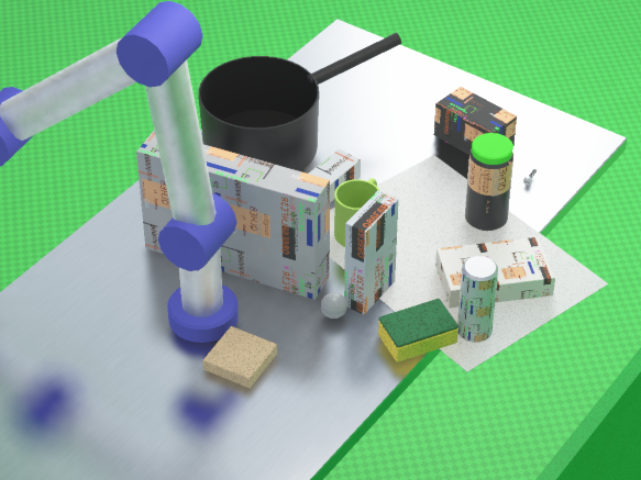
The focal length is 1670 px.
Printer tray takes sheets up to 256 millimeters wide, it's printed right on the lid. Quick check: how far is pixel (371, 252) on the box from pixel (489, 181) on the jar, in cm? 26 centimeters
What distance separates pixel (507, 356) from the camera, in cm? 371 centimeters
